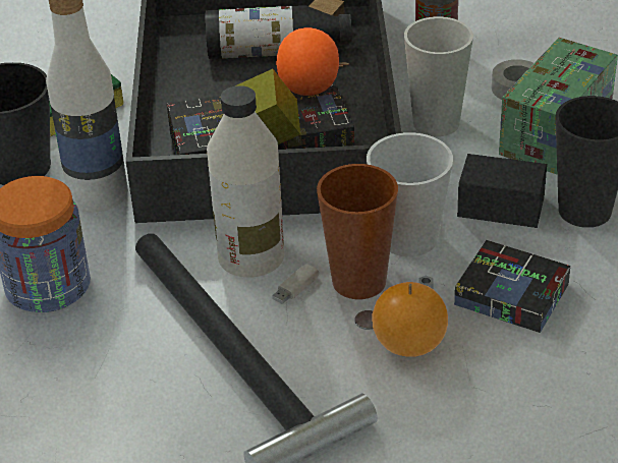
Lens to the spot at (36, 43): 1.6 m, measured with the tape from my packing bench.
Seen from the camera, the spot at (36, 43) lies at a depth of 1.6 m.
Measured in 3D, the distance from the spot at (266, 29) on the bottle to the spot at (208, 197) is 0.27 m.
